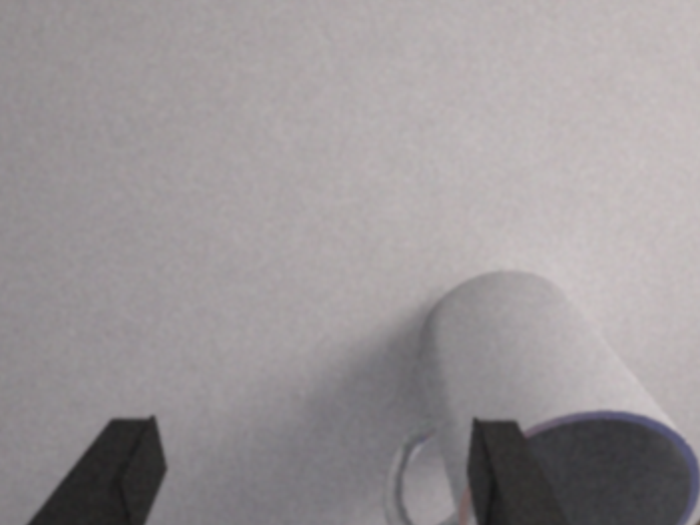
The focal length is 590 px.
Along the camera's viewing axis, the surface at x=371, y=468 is 0.314 m out.
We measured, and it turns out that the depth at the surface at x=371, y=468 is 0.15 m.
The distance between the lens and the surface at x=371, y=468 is 0.15 m.
